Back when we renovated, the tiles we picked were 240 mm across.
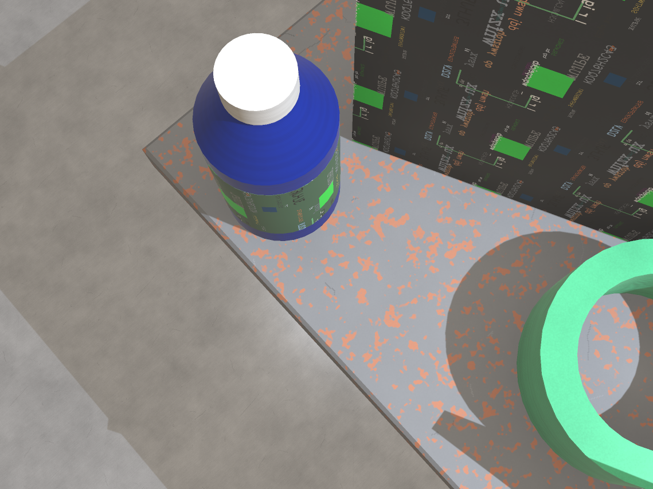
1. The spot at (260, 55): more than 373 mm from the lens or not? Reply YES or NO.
NO
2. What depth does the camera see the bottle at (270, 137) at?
It's roughly 301 mm from the lens.
